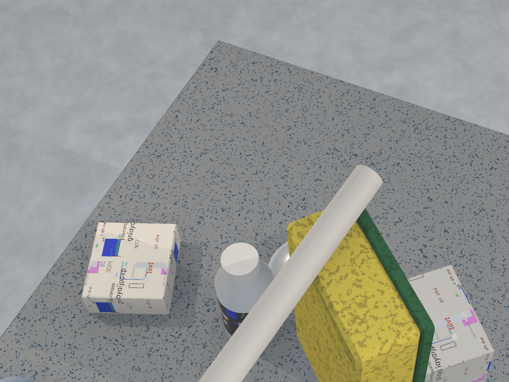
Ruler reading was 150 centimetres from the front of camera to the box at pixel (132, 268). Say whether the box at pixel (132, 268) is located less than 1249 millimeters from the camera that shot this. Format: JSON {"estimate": false}
